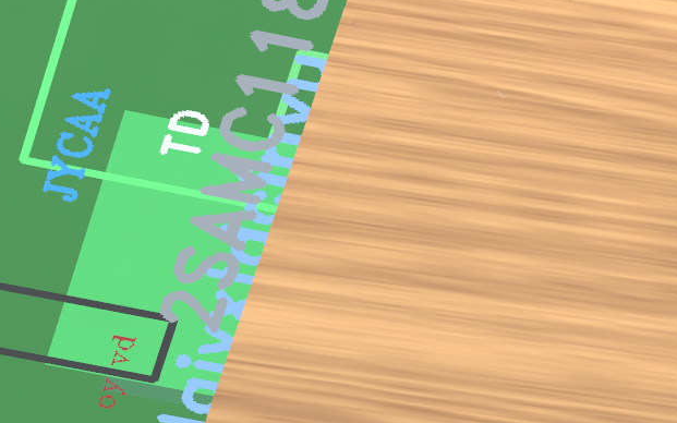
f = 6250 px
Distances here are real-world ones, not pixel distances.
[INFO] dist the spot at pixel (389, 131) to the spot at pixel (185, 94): 0.34m.
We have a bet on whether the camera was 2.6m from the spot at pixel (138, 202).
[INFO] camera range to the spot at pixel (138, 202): 1.32m.
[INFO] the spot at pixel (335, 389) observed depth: 1.53m.
